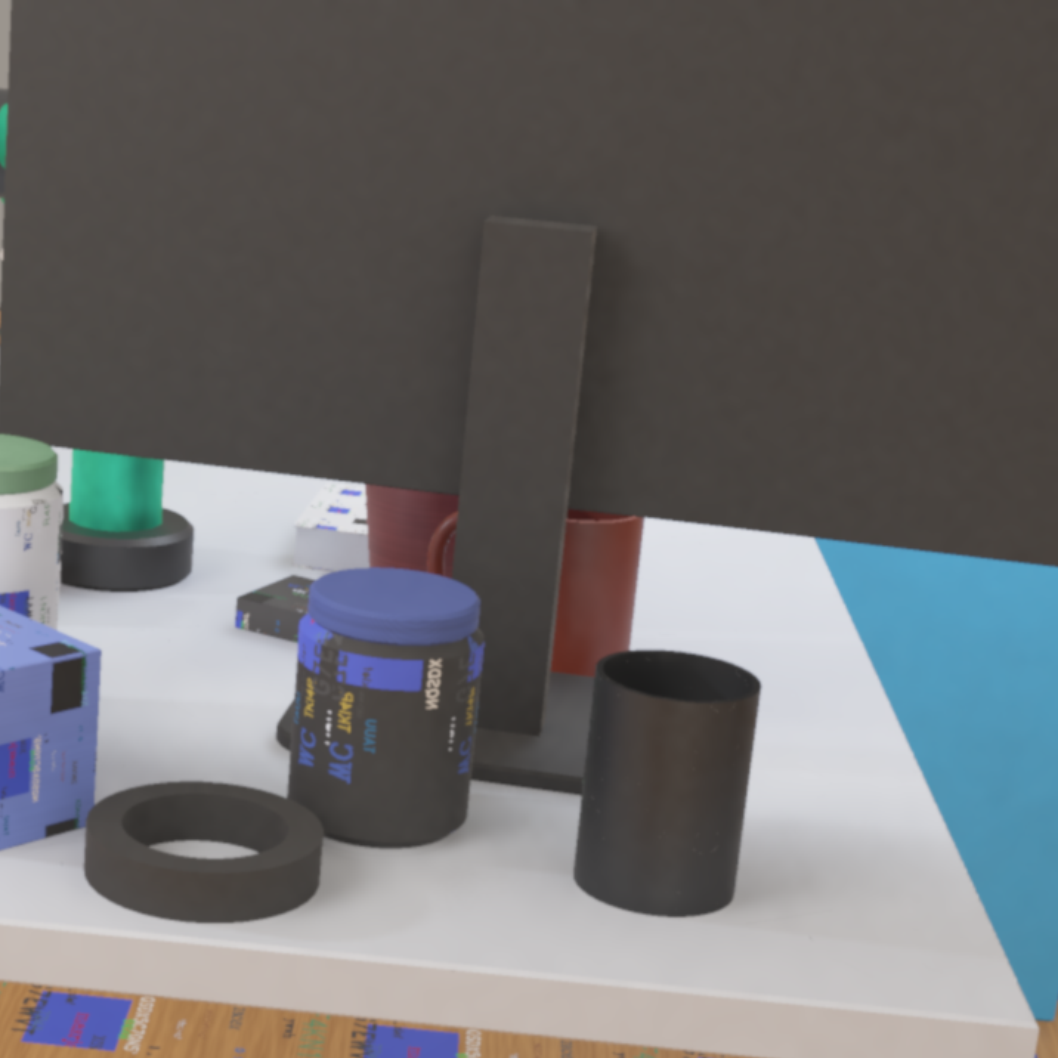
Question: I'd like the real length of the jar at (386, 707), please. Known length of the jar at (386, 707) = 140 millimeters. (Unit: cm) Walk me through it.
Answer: Actual size = 14.0 cm (your figure)
Answer: 14.0 cm
